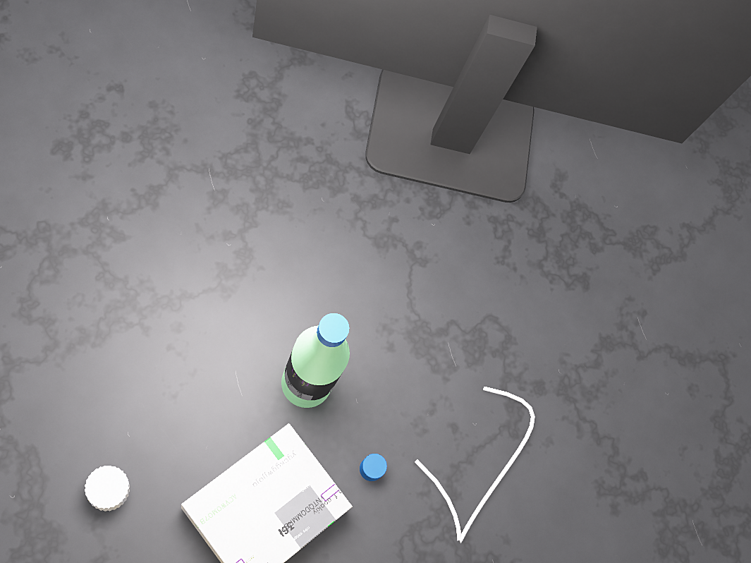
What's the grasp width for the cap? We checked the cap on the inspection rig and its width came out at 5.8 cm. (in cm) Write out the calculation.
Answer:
Actual size = 5.8 cm (from the question)
Answer: 5.8 cm
